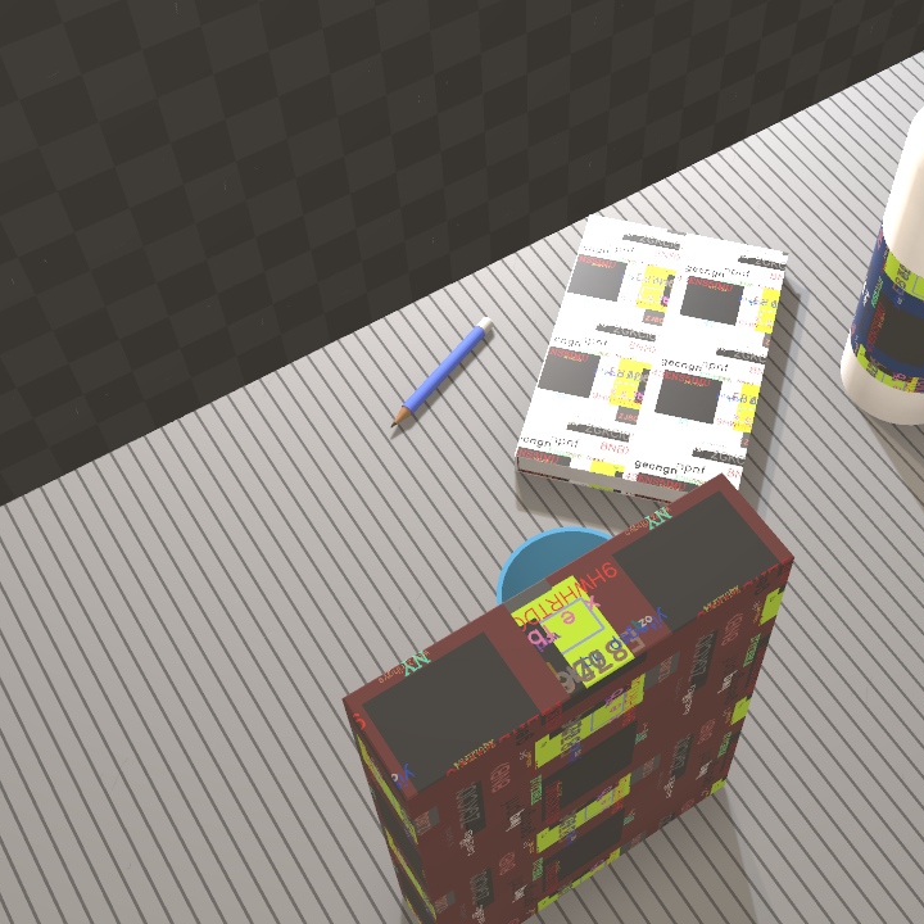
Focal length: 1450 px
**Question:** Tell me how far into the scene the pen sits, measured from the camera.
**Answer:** ~103.3 centimetres.

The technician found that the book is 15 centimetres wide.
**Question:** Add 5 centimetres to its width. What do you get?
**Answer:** 20 centimetres.

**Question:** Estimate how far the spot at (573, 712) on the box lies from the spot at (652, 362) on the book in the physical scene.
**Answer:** ~45 centimetres.

